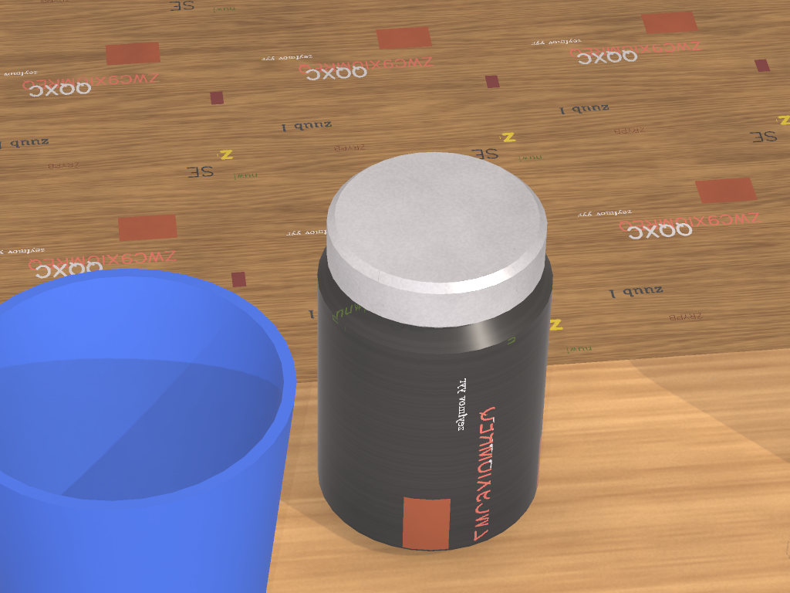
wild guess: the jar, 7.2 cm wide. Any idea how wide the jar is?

About 6 cm

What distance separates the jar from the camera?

About 69.4 cm

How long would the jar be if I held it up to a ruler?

About 10.8 cm

